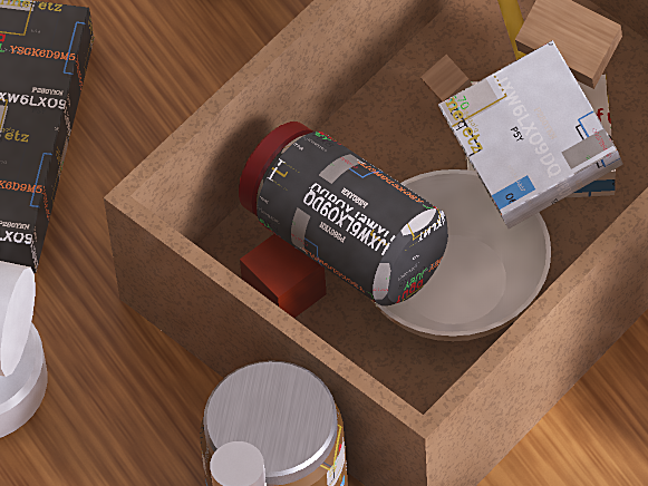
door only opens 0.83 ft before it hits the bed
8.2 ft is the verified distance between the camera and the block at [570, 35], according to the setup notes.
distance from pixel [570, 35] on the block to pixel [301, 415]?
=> Pixel [570, 35] on the block and pixel [301, 415] are 1 ft apart.
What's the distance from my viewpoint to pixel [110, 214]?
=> Measured from the camera, pixel [110, 214] is 8 ft away.
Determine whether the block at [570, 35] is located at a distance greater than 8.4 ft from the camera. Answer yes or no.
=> No
